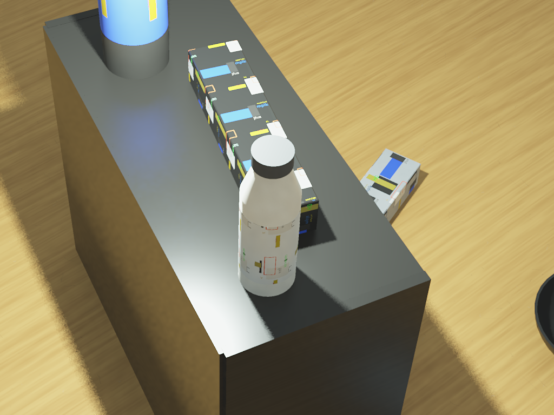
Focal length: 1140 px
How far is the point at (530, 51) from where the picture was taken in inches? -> 62.3 inches.
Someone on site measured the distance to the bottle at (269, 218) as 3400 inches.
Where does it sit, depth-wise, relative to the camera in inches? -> It looks closer to 31.6 inches, so I'd double-check that 3400 inches.
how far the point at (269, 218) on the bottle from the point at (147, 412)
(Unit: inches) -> 17.5 inches.
